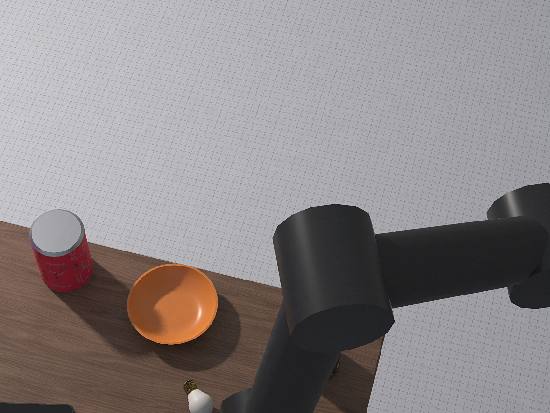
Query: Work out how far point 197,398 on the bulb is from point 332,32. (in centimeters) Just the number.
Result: 159.4
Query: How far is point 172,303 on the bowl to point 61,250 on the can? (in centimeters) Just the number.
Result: 17.9
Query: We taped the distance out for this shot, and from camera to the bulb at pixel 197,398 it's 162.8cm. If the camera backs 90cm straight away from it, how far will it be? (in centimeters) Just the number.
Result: 252.8
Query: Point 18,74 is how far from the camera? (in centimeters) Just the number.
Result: 297.5
